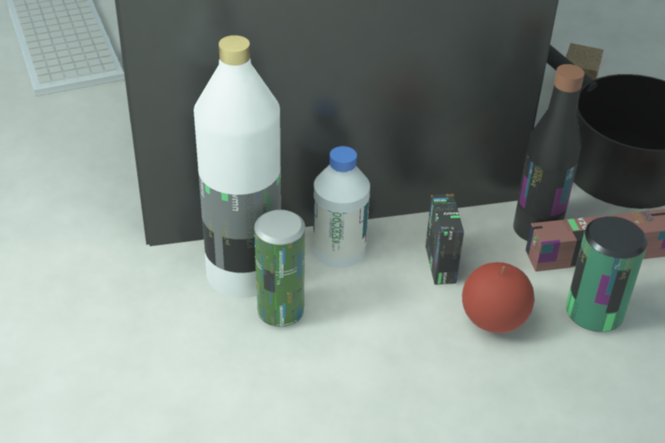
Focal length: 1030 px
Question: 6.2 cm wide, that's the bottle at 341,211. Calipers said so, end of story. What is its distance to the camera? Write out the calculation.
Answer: Physical size = 6.2 cm (as stated)
Endpoints: (314, 206), (368, 207)
Apparent size = sqrt((368 - 314)^2 + (207 - 206)^2) = 54 px
Depth = focal length * physical size / apparent size = 1030 * 6.2 / 54 = 118.3 cm
